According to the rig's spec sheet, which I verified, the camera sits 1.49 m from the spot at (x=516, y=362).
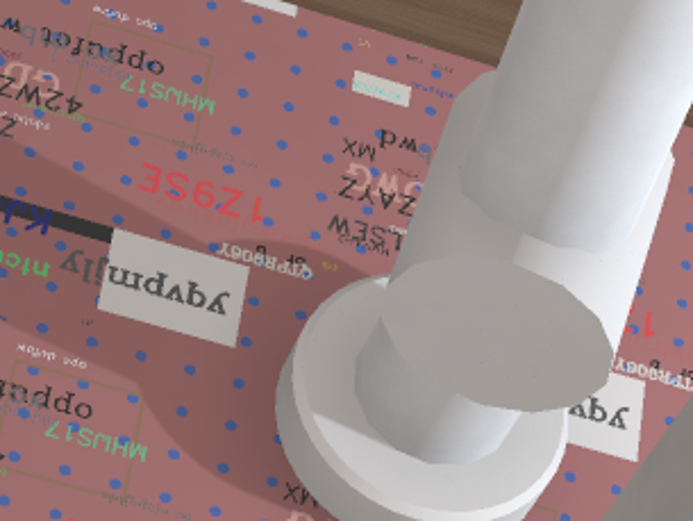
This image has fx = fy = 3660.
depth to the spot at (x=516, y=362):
1.49 m.
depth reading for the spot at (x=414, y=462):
1.59 m.
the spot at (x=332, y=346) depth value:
1.61 m.
